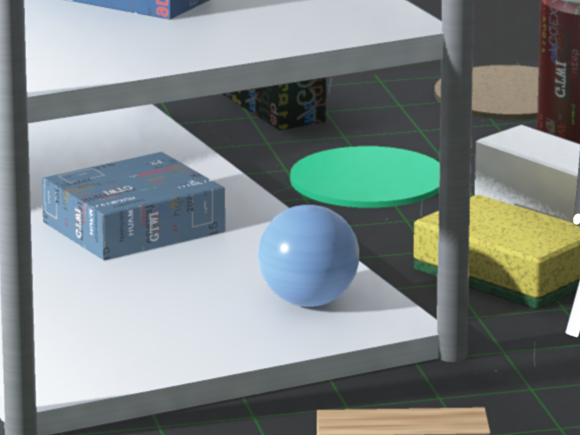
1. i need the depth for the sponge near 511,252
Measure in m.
1.9 m.
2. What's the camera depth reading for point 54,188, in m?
1.97 m.
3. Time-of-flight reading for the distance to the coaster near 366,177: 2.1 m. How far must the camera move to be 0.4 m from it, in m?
1.7 m.
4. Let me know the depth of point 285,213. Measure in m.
1.87 m.
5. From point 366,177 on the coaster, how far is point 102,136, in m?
0.18 m.
